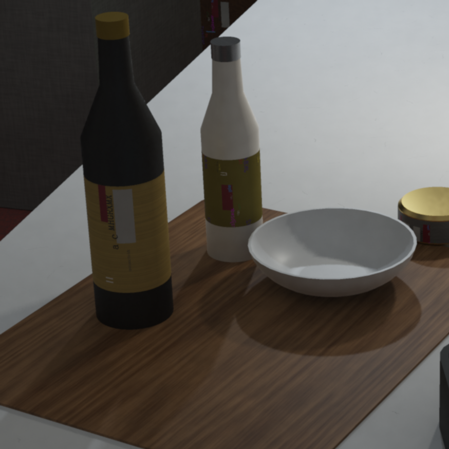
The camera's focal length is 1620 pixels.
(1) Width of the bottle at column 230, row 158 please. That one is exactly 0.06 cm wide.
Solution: 0.06 cm can't be right. It looks like about 0.06 m.
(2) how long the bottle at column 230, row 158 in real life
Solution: 0.24 m.
